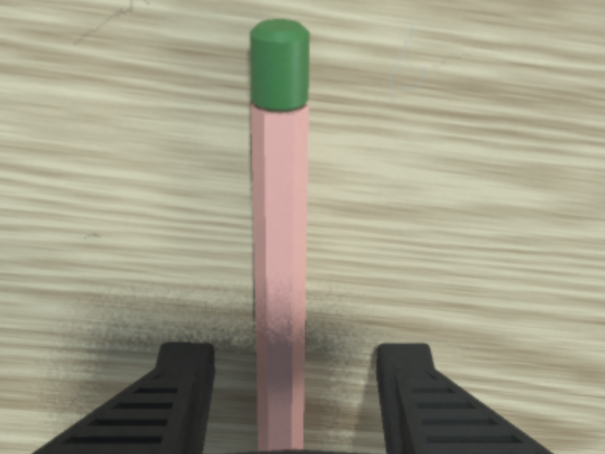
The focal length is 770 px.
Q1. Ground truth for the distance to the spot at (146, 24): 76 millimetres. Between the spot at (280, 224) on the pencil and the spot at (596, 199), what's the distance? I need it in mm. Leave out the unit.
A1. 36

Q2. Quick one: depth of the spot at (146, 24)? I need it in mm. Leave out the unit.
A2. 76

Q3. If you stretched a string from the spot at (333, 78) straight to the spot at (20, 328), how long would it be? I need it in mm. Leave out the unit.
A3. 50

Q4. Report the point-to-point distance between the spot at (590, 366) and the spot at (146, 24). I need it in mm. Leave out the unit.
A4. 69

